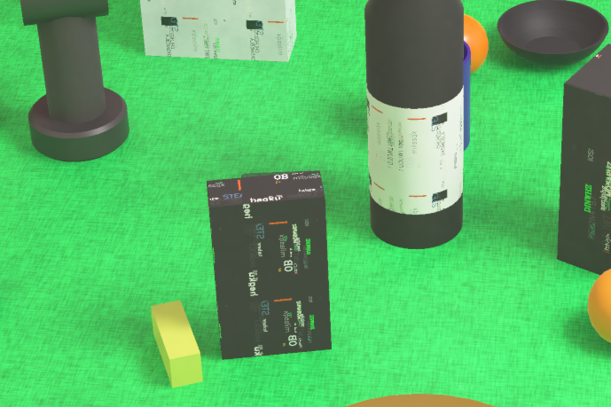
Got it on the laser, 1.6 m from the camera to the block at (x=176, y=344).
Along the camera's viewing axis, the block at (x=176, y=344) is 1.6 m out.
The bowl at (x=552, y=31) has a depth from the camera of 2.05 m.
